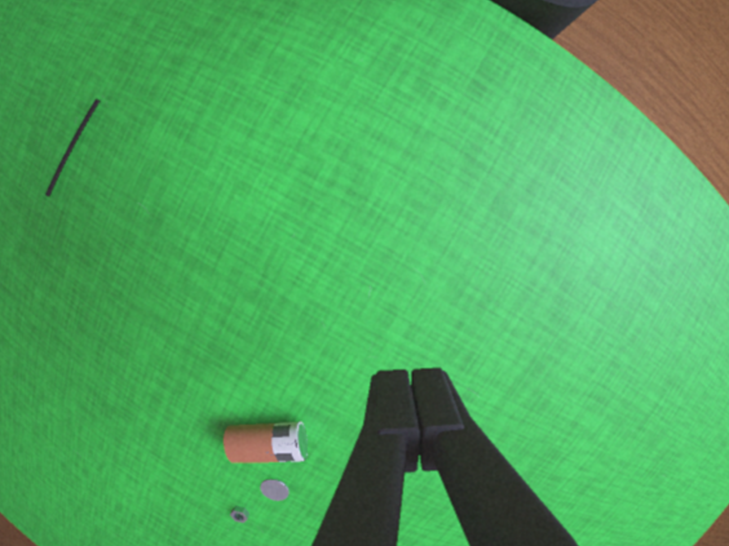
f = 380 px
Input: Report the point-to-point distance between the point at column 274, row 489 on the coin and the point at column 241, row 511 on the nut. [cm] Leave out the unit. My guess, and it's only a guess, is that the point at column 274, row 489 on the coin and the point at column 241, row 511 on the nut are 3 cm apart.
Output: 4
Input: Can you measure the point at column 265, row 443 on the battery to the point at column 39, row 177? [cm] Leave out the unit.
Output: 26
